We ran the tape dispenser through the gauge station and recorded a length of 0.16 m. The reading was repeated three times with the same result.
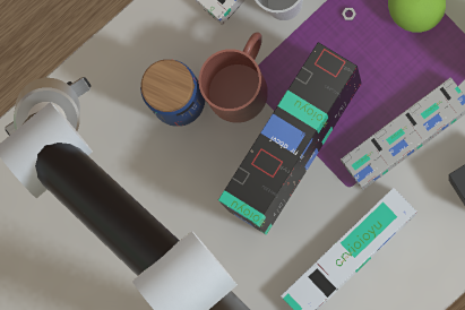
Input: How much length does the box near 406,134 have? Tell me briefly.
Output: Looks like 0.18 m.
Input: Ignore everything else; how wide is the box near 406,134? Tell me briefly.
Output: Something like 0.05 m.
